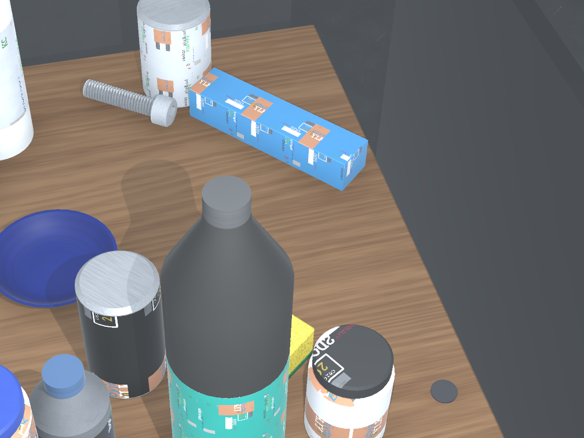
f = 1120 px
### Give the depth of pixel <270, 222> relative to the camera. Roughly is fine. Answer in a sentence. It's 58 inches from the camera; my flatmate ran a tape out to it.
It's 58 inches.

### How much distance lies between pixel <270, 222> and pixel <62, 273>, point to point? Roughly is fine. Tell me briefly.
Straight line: 11 inches.

